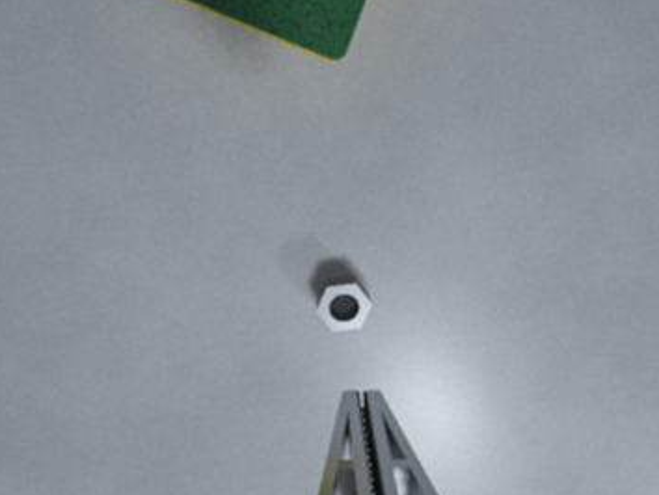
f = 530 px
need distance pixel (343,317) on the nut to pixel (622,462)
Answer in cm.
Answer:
That's roughly 15.7 cm.
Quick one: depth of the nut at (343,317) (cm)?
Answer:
Roughly 21.5 cm.
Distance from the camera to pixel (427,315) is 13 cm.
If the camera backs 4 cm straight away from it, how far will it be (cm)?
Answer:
That comes to 17 cm.
